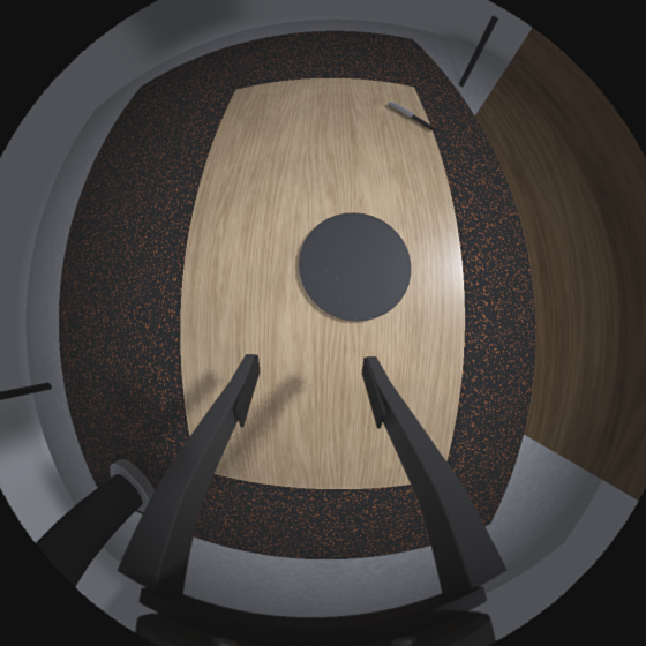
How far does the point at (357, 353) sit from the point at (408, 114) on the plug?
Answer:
About 0.289 metres apart.
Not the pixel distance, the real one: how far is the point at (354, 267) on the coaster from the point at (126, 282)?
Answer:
Around 0.262 metres.
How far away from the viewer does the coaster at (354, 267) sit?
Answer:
Close to 0.18 metres.
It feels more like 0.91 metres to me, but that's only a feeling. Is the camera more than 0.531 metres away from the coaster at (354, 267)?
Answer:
nope
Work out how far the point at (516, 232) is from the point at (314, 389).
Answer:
0.283 metres or so.
